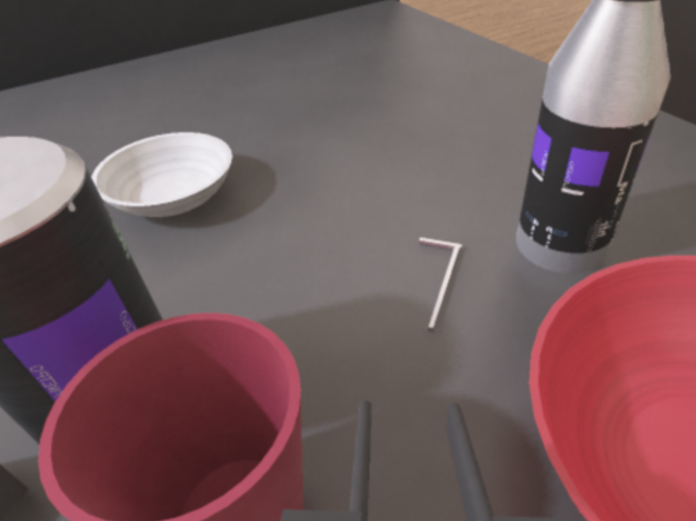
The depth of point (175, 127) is 45.4 centimetres.
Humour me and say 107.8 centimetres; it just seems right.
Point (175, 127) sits 45.4 centimetres from the camera.
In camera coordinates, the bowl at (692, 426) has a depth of 20.5 centimetres.
